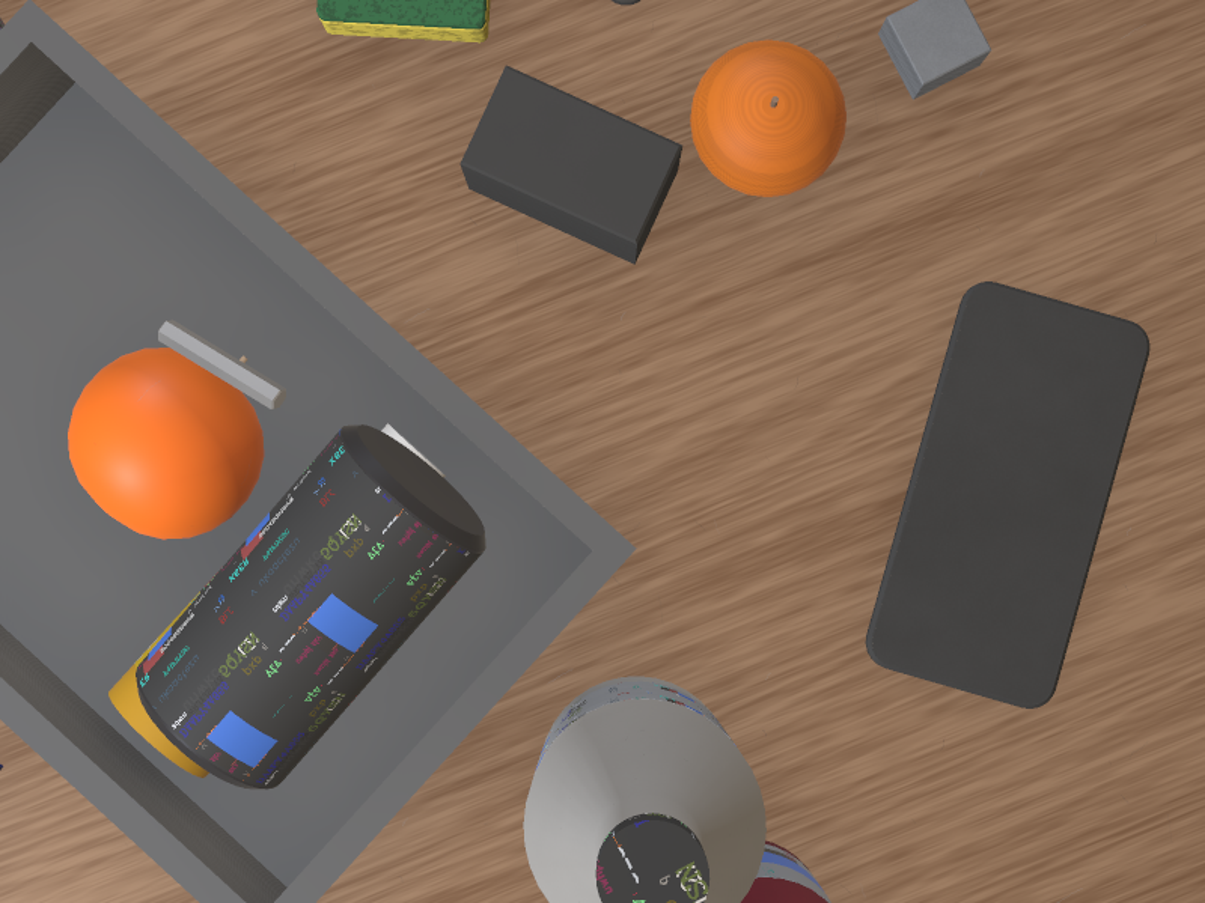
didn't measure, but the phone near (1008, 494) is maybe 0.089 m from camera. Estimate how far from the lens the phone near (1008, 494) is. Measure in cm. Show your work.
Physical span ≈ 15.7 cm
Endpoints: (954, 687), (1062, 301)
Span in the image = √((1062 − 954)² + (687 − 301)²) = 401 px
Focal length ≈ 2320 px
Distance from the camera = focal length × physical span / span in the image = 2320 × 15.7 / 401 = 90.8 cm
